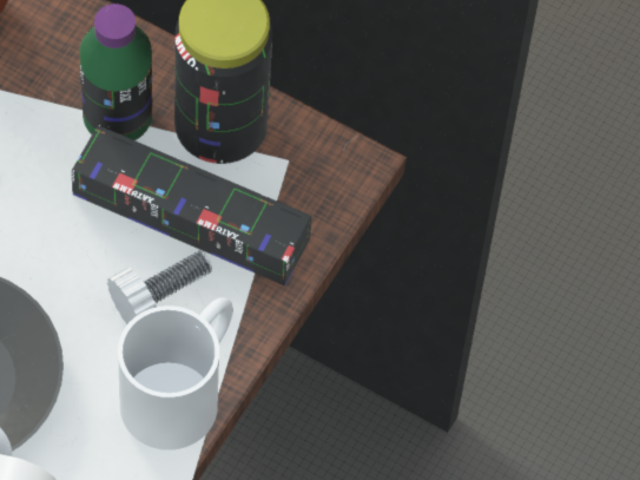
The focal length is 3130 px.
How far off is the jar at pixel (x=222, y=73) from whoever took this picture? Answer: The depth is 2.27 m.
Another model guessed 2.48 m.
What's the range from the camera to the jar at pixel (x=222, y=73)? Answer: The camera is 2.27 m from the jar at pixel (x=222, y=73).
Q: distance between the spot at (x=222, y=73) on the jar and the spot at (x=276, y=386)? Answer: About 0.98 m, straight-line.
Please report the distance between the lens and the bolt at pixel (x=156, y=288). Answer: Roughly 2.29 m.
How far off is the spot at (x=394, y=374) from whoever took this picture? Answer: Around 3.15 m.
